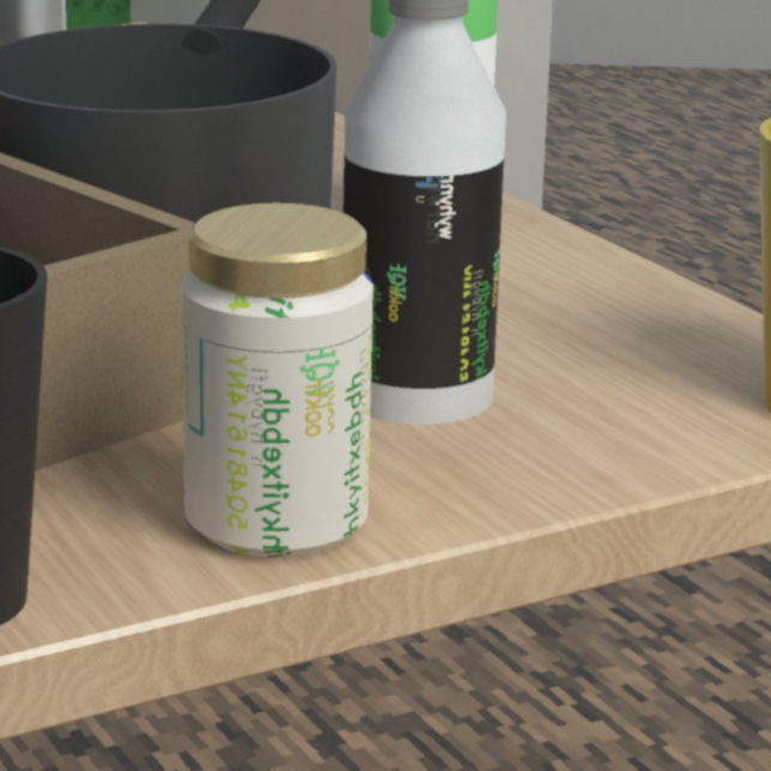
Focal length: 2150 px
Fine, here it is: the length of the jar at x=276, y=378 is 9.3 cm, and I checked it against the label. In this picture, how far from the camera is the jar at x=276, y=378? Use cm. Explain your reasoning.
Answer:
Actual size = 9.3 cm (your figure)
Edge pixels: (277, 204), (277, 557)
Size in the image = 557 − 204 = 353 px
Distance from the camera = focal length × actual size / size in the image = 2150 × 9.3 / 353 = 56.6 cm
